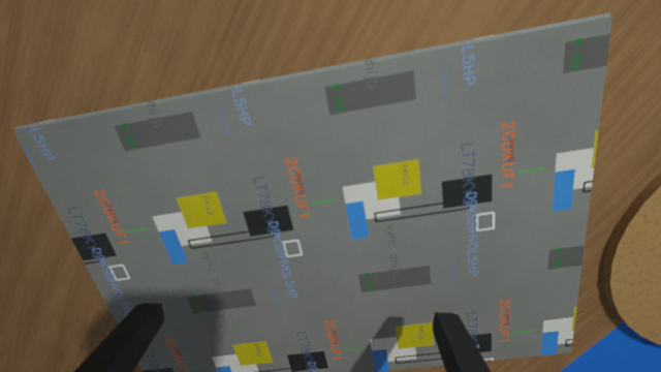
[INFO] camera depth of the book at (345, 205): 0.111 metres
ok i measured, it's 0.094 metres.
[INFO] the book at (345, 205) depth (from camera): 0.094 metres
